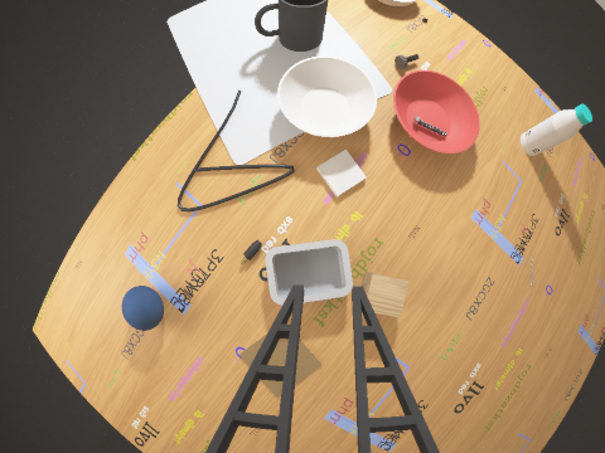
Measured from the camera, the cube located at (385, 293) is 12 inches away.
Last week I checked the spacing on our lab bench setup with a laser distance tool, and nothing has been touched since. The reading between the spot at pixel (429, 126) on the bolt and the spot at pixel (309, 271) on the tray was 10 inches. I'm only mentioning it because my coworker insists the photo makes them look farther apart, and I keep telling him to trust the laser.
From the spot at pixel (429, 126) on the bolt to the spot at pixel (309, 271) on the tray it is 10 inches.
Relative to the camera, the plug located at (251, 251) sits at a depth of 13 inches.
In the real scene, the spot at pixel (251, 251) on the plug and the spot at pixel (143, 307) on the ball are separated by 6 inches, point to point.
